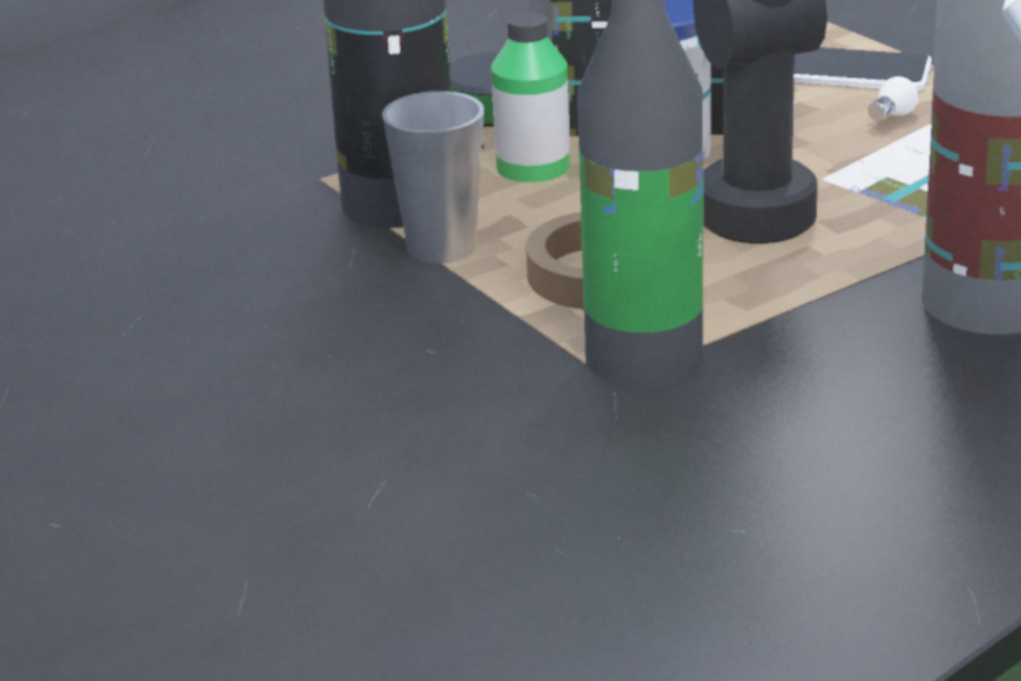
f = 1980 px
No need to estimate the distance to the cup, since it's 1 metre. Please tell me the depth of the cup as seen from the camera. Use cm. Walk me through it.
Depth = 100.0 cm (from the question)
No estimate is needed, so the answer is 100.0 cm.
